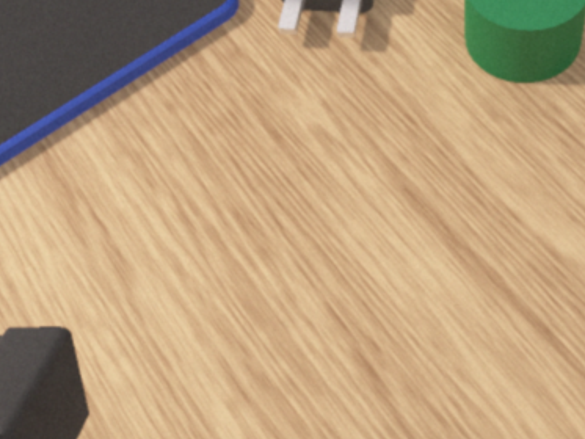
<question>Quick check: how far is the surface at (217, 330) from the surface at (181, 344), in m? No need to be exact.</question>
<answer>0.01 metres</answer>
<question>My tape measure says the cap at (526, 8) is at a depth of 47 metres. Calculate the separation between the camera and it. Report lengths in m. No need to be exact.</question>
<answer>That 47 metres doesn't fit this picture. I'd estimate 0.28 metres.</answer>
